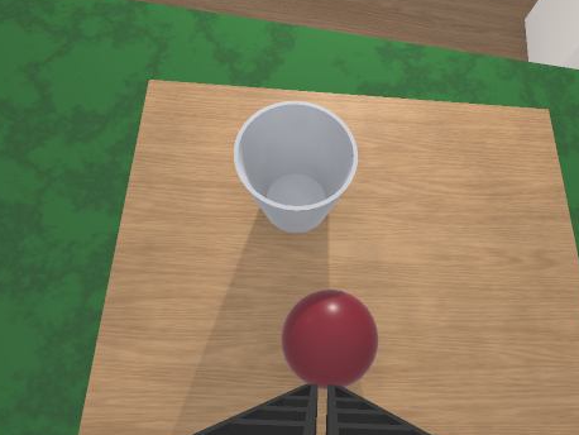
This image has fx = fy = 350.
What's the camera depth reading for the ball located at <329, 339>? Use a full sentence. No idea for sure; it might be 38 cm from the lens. The ball located at <329, 339> has a depth from the camera of 21.3 cm.
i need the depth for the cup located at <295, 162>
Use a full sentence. The z-distance from the camera to the cup located at <295, 162> is 31.6 cm.
